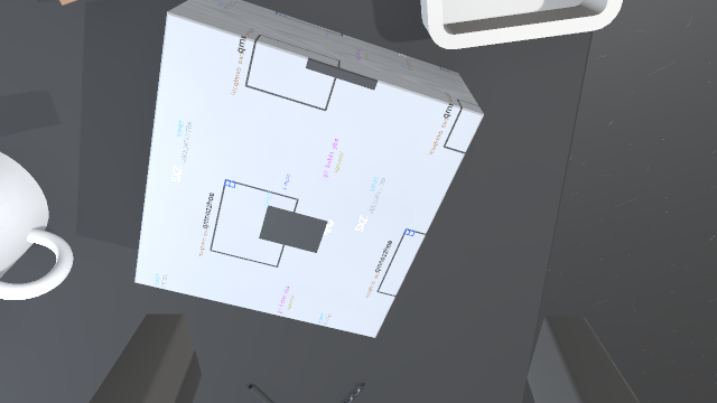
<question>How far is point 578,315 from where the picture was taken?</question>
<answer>Approx. 1532 mm</answer>
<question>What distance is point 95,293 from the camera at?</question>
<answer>Approx. 399 mm</answer>
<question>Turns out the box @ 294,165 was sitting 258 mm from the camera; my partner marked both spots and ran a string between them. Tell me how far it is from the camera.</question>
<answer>258 mm</answer>
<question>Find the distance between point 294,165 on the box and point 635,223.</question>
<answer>Approx. 1363 mm</answer>
